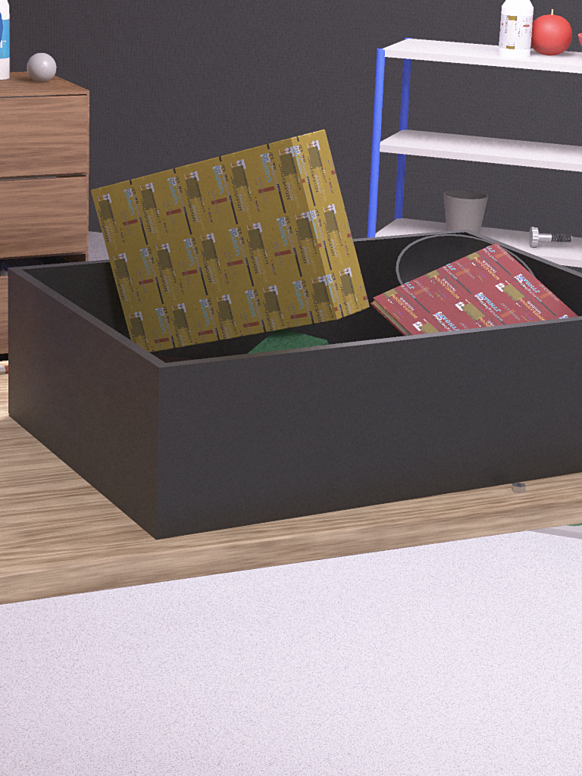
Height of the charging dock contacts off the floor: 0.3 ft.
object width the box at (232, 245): 0.6 ft
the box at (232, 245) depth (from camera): 6.5 ft
